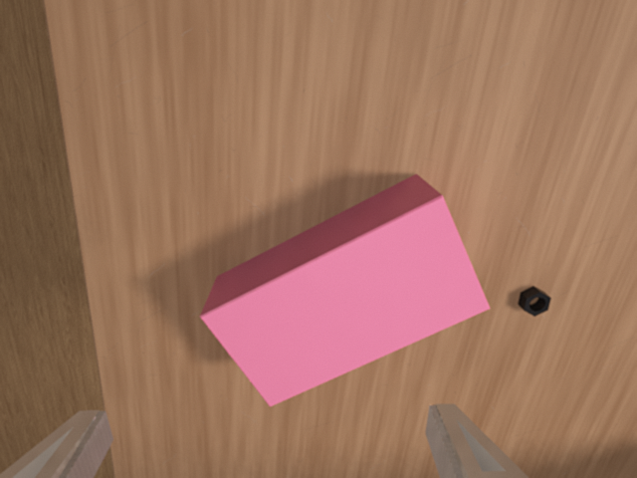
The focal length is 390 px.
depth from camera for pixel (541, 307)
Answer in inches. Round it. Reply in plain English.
Pixel (541, 307) has a depth from the camera of 10 in.
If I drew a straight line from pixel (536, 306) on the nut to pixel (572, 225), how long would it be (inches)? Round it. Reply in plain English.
The vector from pixel (536, 306) on the nut to pixel (572, 225) has a length of 2 in.
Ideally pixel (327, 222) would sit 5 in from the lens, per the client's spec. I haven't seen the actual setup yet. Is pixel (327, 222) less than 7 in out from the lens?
nope
